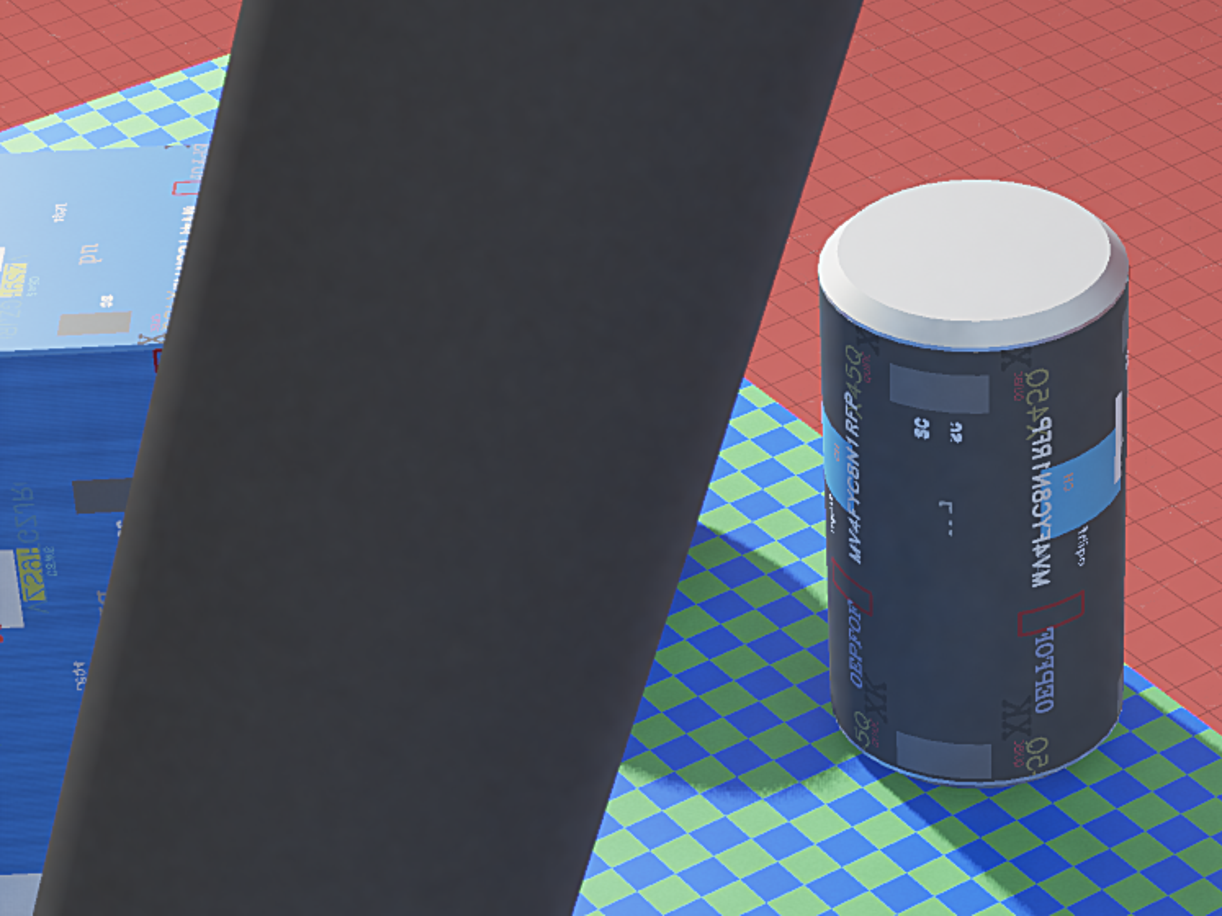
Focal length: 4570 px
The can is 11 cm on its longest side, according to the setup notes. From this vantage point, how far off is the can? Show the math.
Real size ≈ 11.0 cm, as given
Edges: (973, 180), (973, 787)
Apparent size = 787 − 180 = 607 px
Distance from the camera = focal length × real size ÷ apparent size = 4570 × 11.0 ÷ 607 = 82.8 cm
